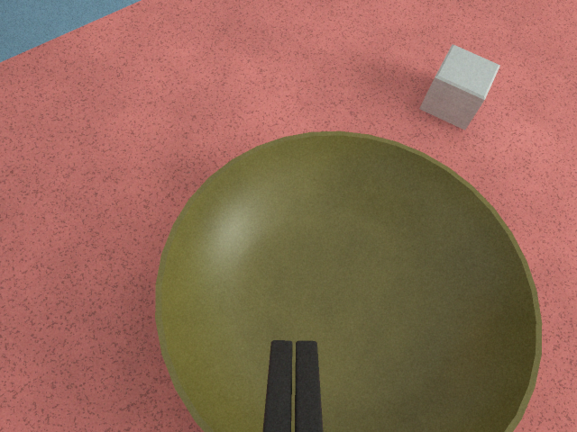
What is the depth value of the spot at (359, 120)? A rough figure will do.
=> 37cm.
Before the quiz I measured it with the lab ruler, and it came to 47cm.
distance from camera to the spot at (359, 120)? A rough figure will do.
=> 47cm.
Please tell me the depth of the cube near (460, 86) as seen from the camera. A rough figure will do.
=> 44cm.
